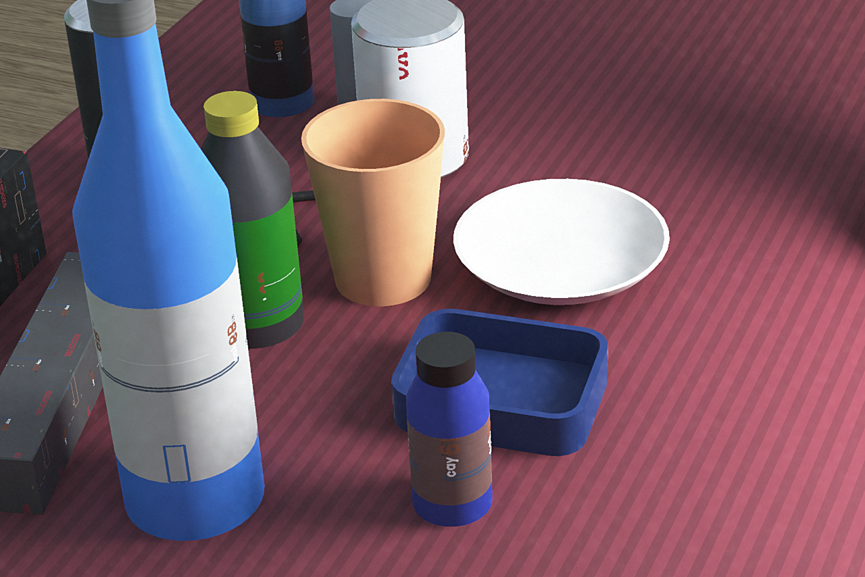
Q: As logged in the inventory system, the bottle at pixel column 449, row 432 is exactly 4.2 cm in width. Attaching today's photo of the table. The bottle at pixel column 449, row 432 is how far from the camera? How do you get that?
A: Physical span = 4.2 cm, as given
Edges: (408, 431), (490, 427)
Span in the image = √((490 − 408)² + (431 − 427)²) = 82 px
Focal length ≈ 1900 px
Distance = focal length × physical span / span in the image = 1900 × 4.2 / 82 = 97.3 cm
